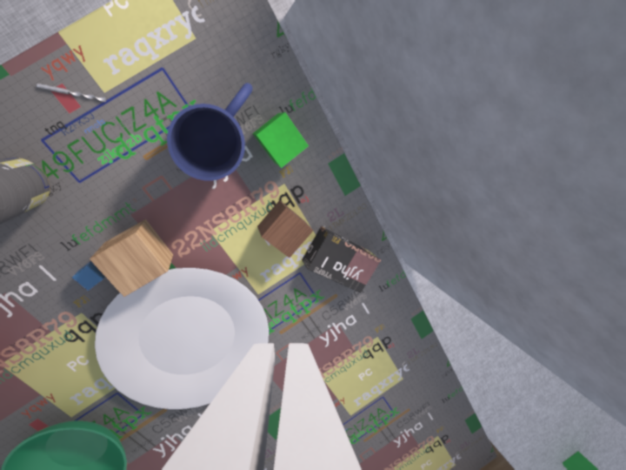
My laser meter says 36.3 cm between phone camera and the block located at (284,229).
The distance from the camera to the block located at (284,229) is 36.3 cm.
